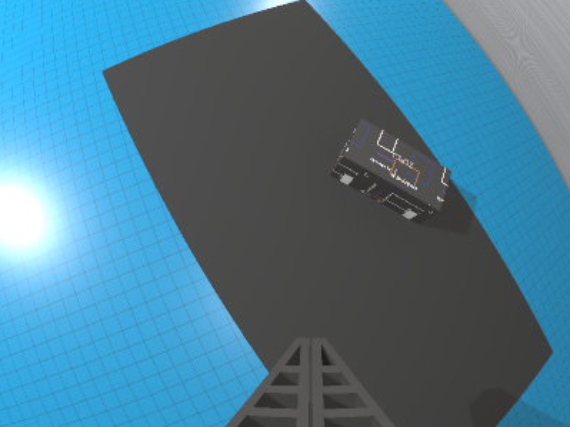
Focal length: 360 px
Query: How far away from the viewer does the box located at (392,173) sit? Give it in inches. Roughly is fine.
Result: 10 in.
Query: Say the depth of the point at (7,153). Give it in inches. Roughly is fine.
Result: 9 in.
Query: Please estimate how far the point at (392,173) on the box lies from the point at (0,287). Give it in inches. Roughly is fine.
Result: 12 in.
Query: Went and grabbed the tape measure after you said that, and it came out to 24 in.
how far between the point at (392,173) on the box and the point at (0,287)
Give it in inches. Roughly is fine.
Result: 24 in.
